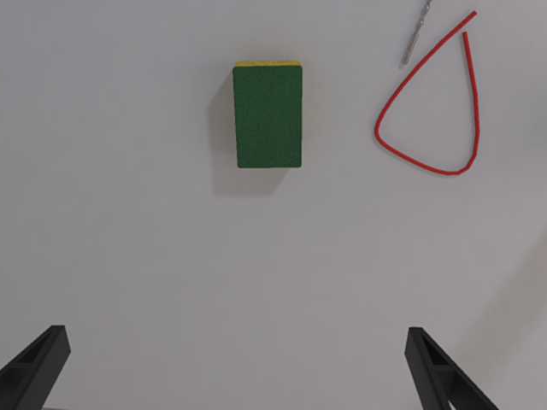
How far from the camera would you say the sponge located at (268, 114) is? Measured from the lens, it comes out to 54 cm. 54 cm.
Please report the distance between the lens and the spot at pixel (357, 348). 74.2 cm.
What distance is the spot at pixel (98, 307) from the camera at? 71.5 cm.
